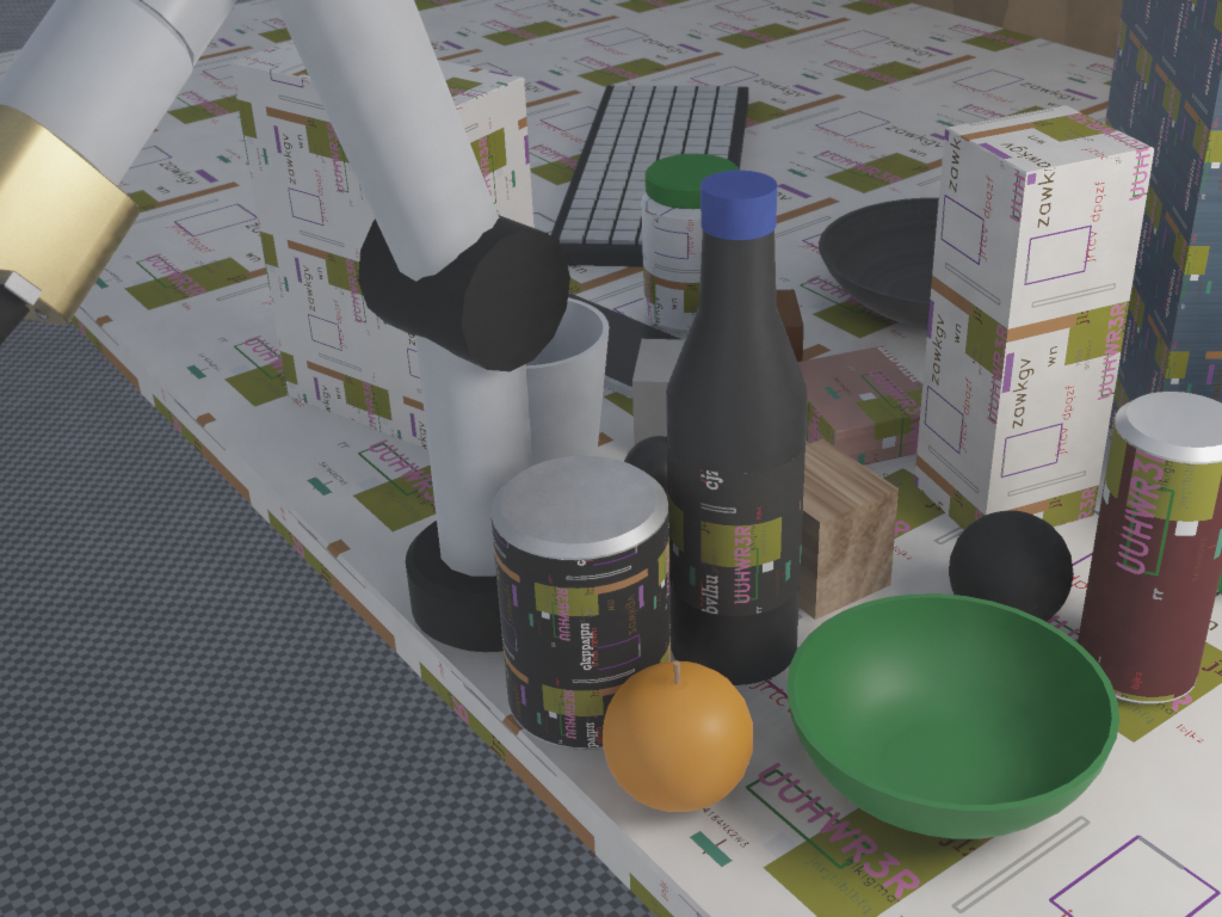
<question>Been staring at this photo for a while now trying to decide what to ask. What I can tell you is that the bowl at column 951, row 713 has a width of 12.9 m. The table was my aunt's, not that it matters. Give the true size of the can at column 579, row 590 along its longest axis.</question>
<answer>12.6 cm</answer>
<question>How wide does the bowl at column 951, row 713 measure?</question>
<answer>About 12.9 cm, going by the photo. Is 12.9 m a typo?</answer>
